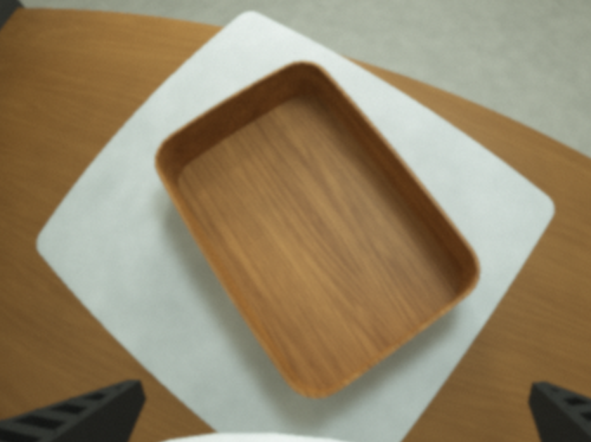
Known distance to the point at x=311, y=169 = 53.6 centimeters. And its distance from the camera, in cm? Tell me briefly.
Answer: Depth: 53.6 centimeters.
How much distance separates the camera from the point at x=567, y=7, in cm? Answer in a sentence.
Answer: It's 158.1 centimeters away.
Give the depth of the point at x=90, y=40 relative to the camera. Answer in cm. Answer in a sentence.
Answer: The depth is 68.8 centimeters.
